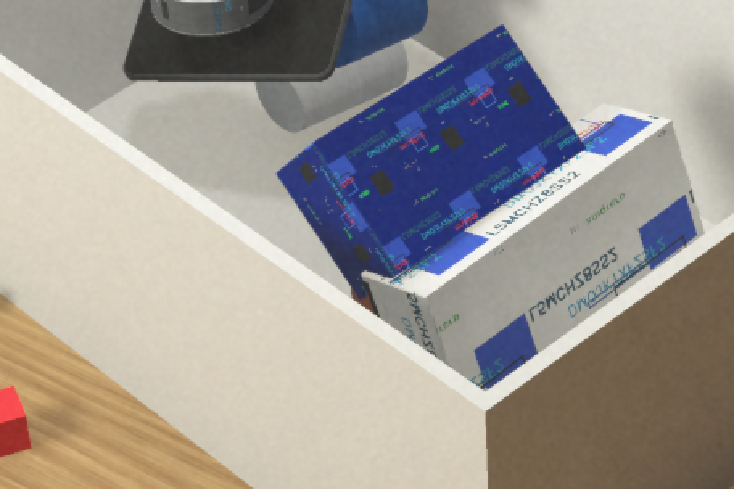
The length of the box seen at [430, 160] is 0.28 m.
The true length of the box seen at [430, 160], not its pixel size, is 0.28 m.
